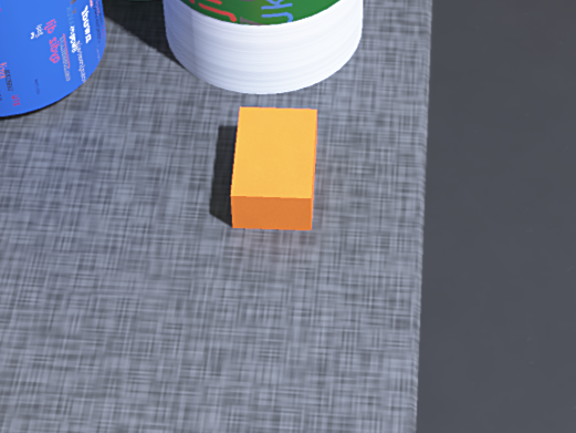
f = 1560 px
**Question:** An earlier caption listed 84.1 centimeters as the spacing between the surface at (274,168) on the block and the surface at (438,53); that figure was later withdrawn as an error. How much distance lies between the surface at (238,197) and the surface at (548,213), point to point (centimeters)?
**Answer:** 93.3 centimetres

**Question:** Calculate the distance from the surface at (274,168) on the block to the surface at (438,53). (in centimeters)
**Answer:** 105.3 centimetres

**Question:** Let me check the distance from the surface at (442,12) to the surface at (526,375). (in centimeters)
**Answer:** 47.6 centimetres

